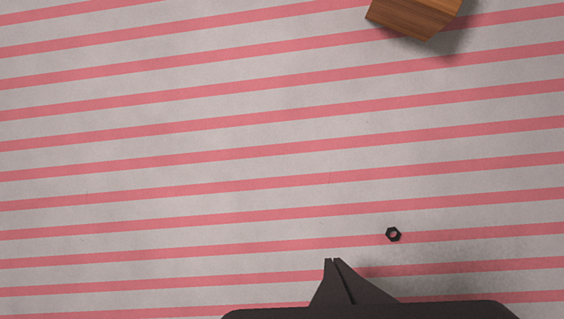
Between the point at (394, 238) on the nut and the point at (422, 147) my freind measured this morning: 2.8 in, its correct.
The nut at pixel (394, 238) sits 9 in from the camera.
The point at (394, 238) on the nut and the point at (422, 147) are 2.8 in apart.
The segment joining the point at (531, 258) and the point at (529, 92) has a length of 4.8 in.
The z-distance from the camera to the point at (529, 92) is 8.4 in.
